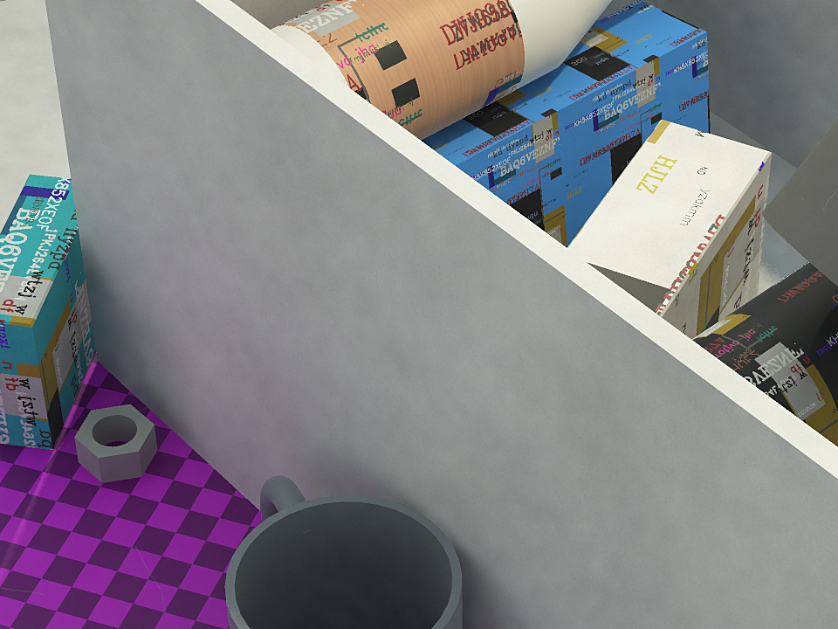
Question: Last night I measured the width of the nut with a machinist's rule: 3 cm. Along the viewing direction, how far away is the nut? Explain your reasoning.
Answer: True size = 3.0 cm, as given
Opposite edges: (77, 449), (155, 437)
Size in the image = √((155 − 77)² + (449 − 437)²) = 79 px
Focal length ≈ 2440 px
Distance = focal length × true size / size in the image = 2440 × 3.0 / 79 = 92.7 cm
